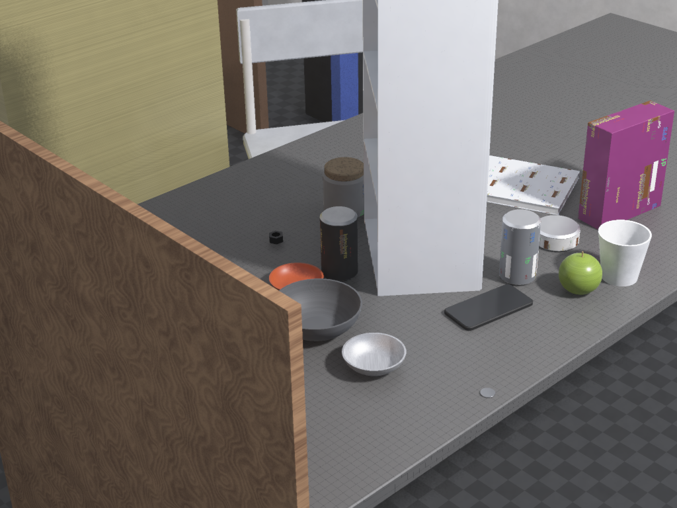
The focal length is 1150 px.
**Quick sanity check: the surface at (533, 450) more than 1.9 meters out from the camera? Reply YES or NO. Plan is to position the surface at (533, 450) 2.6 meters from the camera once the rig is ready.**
YES

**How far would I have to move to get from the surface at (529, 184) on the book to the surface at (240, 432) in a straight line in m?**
~1 meter

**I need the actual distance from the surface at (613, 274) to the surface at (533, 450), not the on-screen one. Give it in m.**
~1 meter

